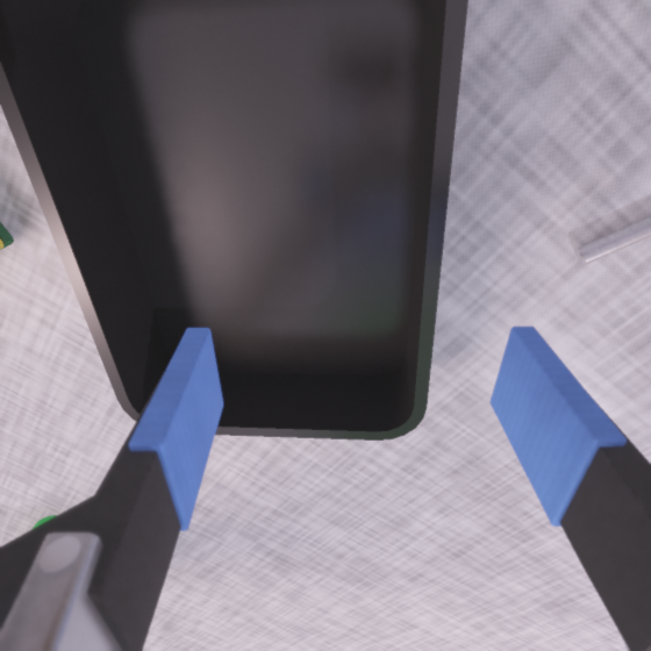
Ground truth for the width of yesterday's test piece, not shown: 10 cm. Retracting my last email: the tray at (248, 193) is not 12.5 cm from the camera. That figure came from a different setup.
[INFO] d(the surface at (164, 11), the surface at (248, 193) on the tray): 7.1 cm
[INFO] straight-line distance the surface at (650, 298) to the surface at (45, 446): 38.2 cm
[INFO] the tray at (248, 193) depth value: 18.6 cm
